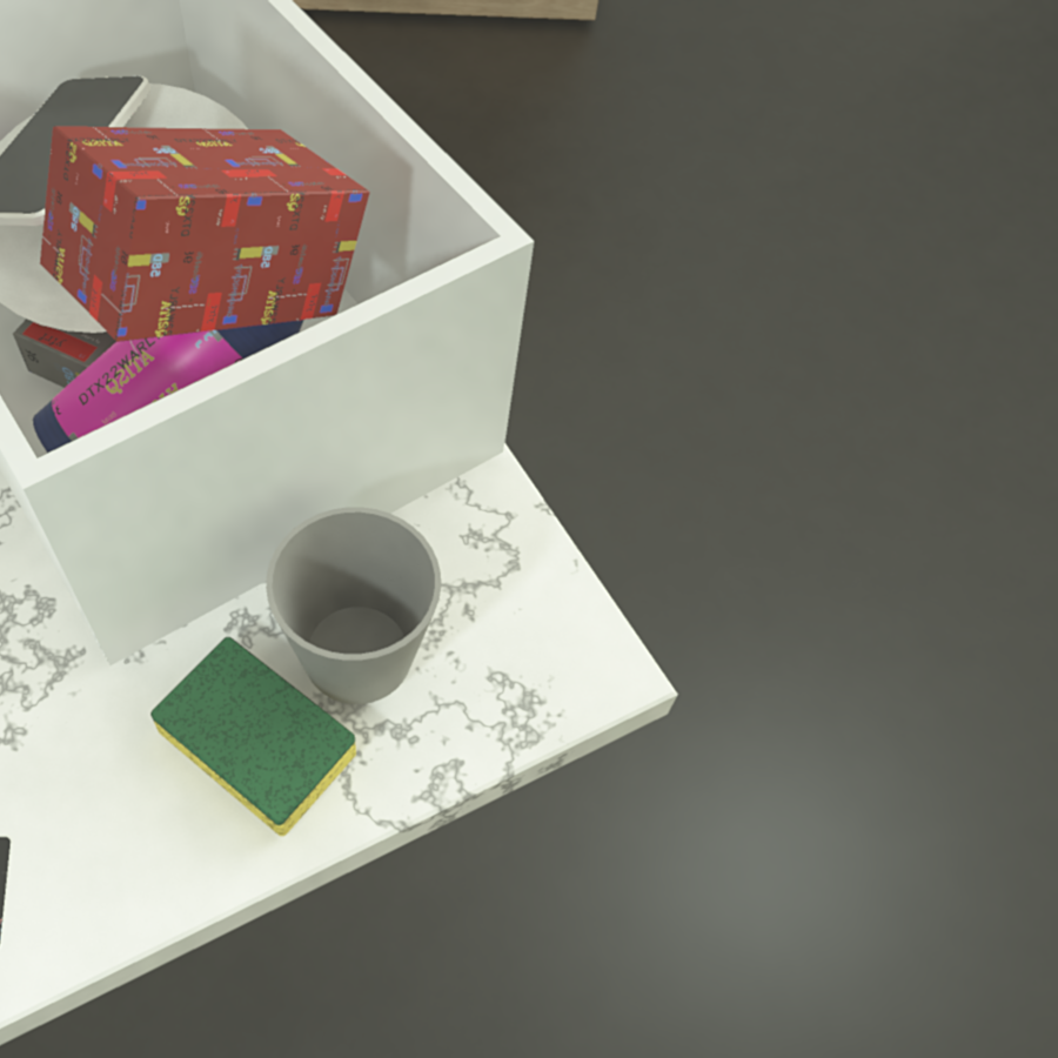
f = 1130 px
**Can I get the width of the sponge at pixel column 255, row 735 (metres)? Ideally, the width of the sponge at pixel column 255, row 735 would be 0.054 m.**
0.06

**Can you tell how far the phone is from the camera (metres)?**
0.68

